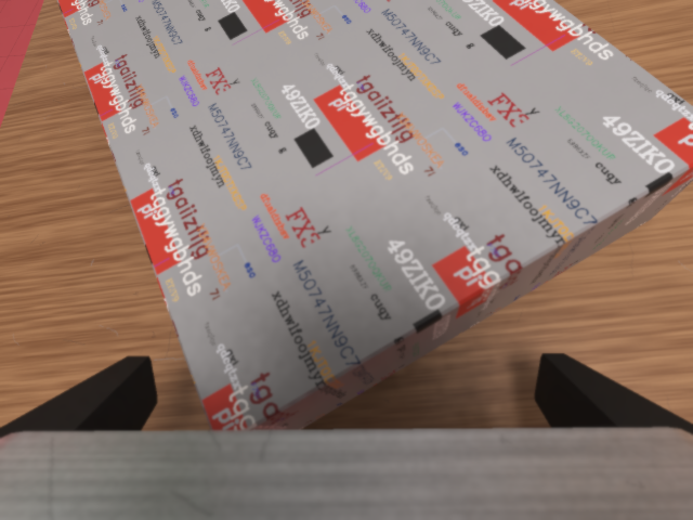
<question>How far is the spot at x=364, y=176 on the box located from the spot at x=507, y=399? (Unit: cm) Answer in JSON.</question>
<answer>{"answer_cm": 9}</answer>
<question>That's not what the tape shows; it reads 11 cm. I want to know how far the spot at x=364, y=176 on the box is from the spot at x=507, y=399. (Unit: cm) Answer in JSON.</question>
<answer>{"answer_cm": 11}</answer>
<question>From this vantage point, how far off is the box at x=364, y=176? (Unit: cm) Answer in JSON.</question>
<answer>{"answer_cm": 16}</answer>
